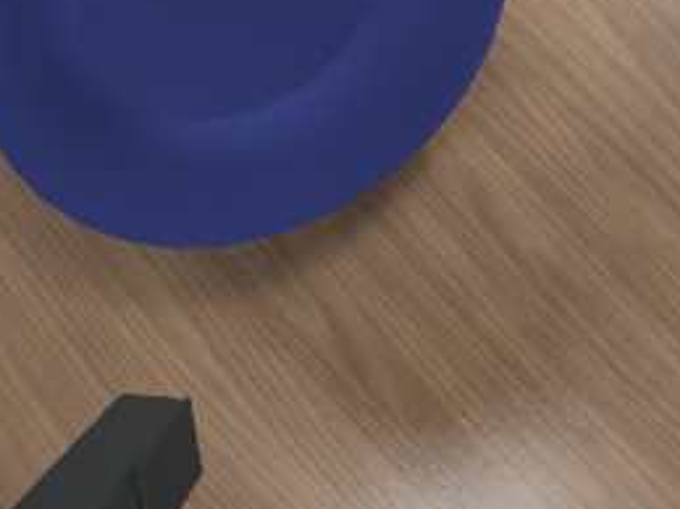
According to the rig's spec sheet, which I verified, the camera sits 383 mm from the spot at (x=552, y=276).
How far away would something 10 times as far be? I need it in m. 3.83 meters.
